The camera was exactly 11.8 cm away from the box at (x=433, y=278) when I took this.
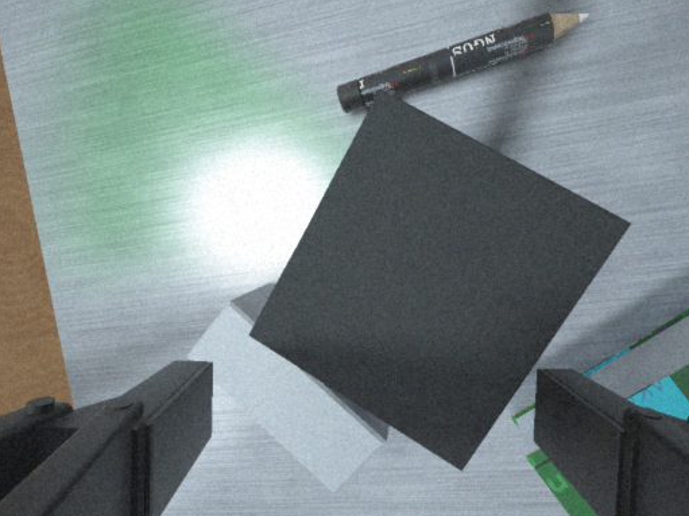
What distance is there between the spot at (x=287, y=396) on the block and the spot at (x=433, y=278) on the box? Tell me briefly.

Straight line: 9.9 cm.

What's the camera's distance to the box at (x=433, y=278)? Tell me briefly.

11.8 cm.

